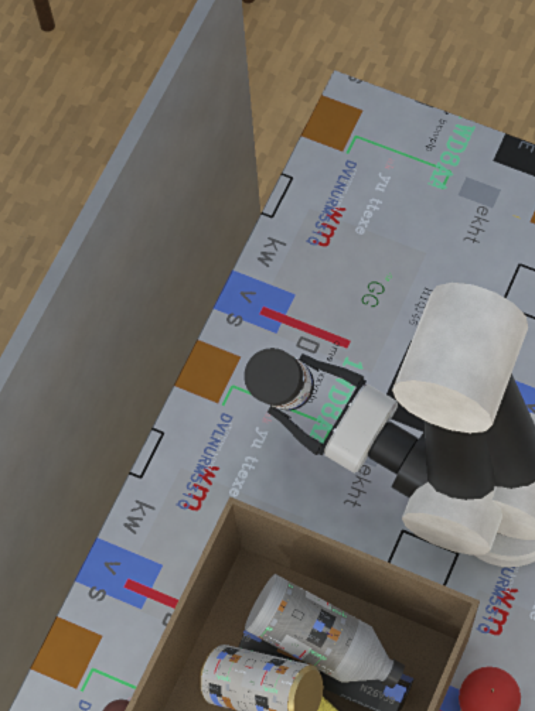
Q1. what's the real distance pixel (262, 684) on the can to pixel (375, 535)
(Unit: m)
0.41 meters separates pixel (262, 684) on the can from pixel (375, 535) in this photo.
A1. 0.41 meters

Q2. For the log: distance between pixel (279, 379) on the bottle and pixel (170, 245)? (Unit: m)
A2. 0.8 meters

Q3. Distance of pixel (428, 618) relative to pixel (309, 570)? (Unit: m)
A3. 0.2 meters

